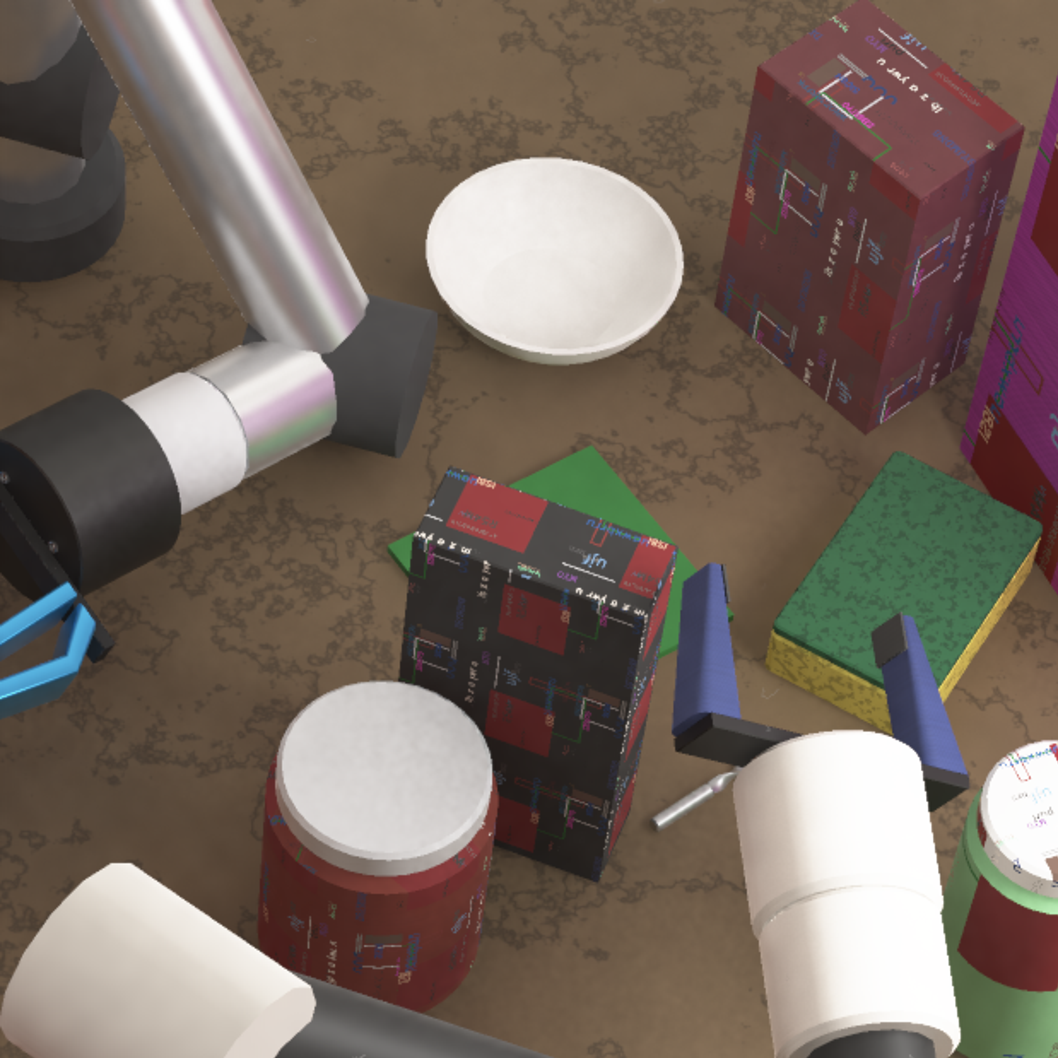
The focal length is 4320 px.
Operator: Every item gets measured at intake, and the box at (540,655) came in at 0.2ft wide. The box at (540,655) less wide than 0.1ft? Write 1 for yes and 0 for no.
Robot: 0
